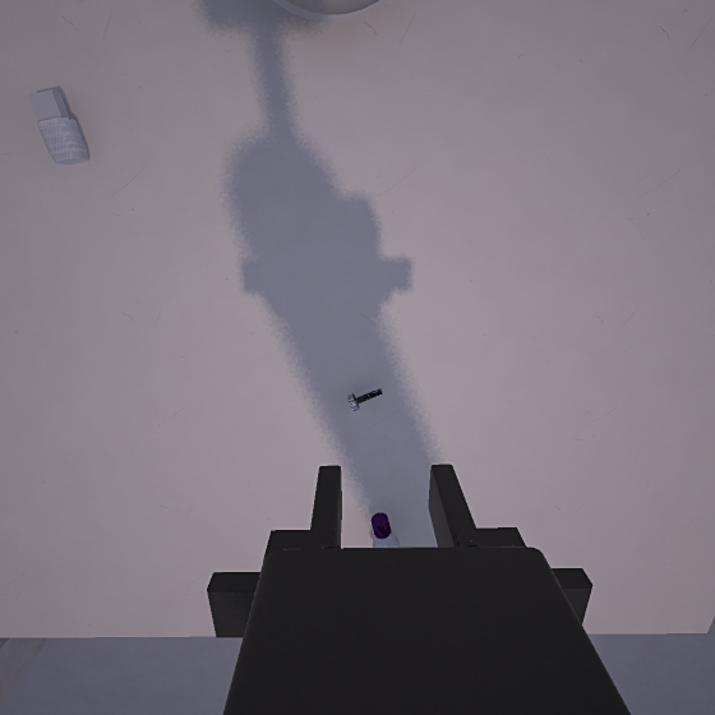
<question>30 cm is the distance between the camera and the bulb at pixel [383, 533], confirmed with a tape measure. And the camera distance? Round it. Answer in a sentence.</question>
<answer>In camera coordinates, the bulb at pixel [383, 533] has a depth of 30 cm.</answer>
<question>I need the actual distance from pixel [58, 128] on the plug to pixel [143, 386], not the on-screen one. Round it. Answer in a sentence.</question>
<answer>The straight-line distance between pixel [58, 128] on the plug and pixel [143, 386] is 16 cm.</answer>
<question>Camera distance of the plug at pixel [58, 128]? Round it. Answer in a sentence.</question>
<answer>The plug at pixel [58, 128] has a depth from the camera of 21 cm.</answer>
